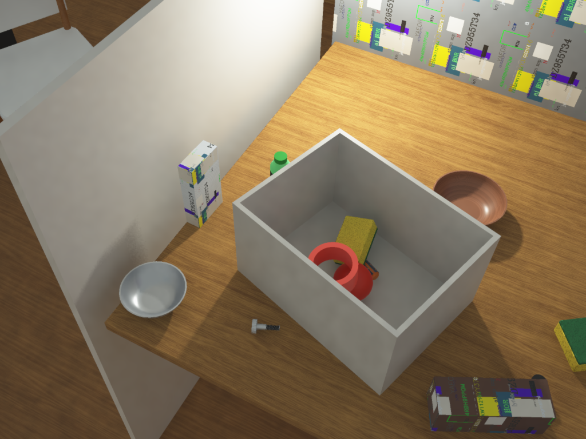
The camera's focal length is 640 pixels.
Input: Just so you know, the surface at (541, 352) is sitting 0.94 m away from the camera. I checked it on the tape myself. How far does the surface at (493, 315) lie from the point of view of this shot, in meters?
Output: 0.98 m
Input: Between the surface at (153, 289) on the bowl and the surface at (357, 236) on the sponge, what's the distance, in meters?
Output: 0.33 m
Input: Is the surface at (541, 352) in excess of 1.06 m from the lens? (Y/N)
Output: N
